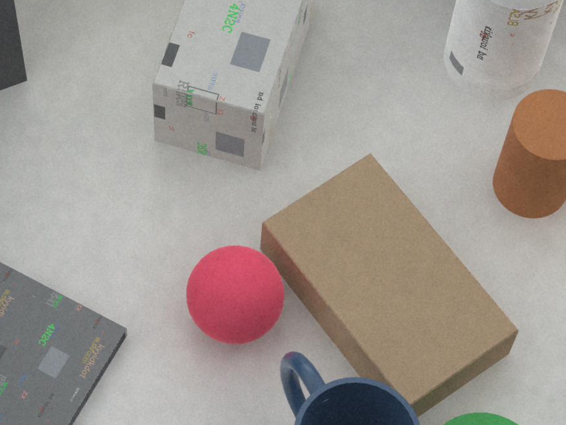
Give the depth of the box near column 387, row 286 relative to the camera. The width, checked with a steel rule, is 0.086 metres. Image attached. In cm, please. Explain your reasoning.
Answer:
True size ≈ 8.6 cm (from the question)
Edge pixels: (328, 335), (443, 240)
Size in pixels = √((443 − 328)² + (335 − 240)²) = 149 px
Focal length ≈ 1800 px
Distance from the camera = focal length × true size / size in pixels = 1800 × 8.6 / 149 = 103.9 cm
